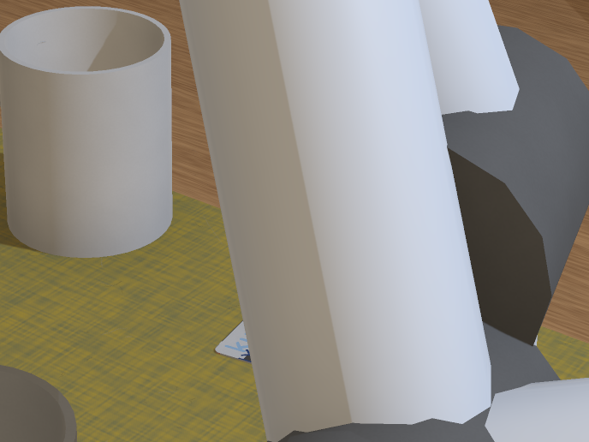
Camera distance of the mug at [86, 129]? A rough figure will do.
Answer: It's roughly 77cm from the lens.
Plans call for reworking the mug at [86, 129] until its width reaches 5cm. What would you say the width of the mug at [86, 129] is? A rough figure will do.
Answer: 8cm
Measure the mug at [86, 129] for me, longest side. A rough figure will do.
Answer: I'd say 12cm.
